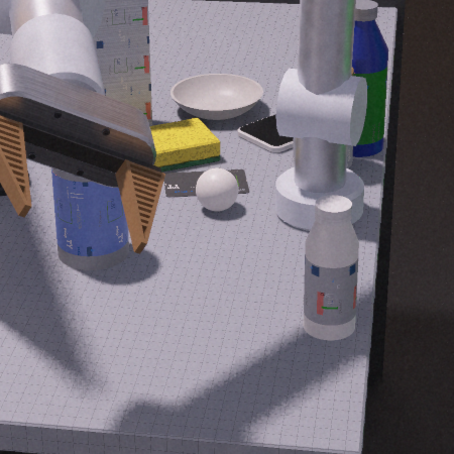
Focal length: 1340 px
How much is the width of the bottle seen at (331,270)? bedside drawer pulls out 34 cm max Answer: 4.4 cm
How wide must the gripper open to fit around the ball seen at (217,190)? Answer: 4.1 cm
